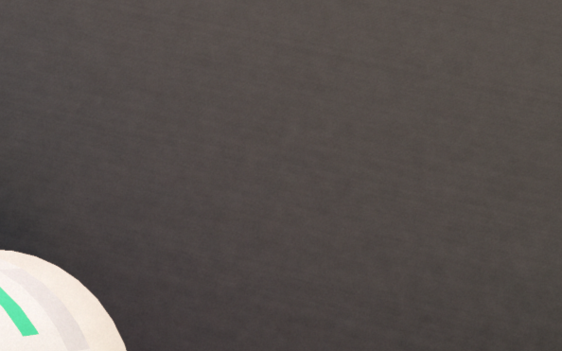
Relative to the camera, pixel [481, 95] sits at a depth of 36.1 centimeters.
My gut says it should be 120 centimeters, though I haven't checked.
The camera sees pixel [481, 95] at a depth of 36.1 centimeters.
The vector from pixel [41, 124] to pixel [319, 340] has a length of 7.5 centimeters.
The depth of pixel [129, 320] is 43.2 centimeters.
